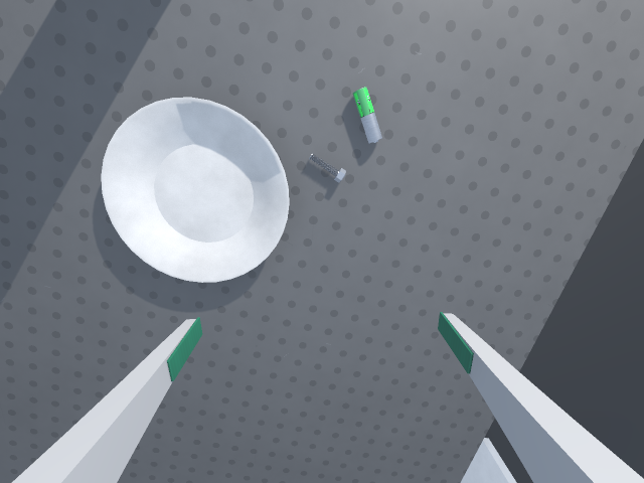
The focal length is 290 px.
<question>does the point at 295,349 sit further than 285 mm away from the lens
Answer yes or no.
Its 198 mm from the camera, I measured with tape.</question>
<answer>No.</answer>
